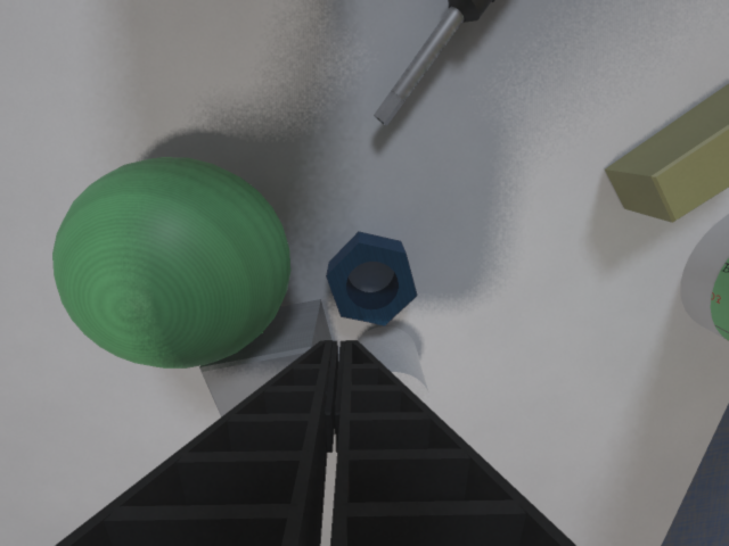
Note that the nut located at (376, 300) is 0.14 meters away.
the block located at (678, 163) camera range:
0.11 meters
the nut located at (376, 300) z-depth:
0.14 meters
